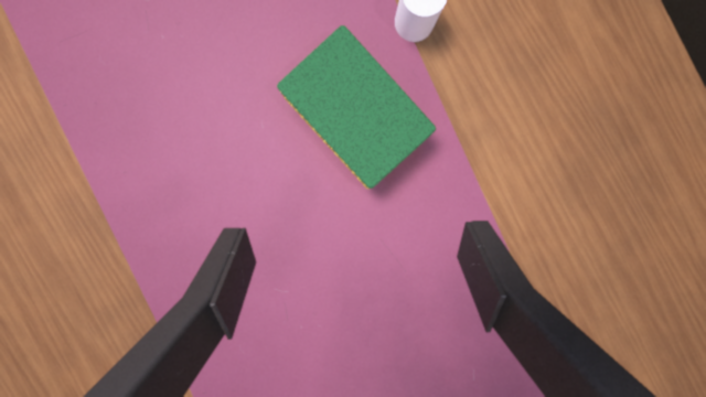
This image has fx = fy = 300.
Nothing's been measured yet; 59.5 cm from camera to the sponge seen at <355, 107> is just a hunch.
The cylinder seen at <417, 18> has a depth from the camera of 20.5 cm.
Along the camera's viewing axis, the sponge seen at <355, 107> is 20.9 cm out.
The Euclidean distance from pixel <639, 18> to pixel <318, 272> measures 32.1 cm.
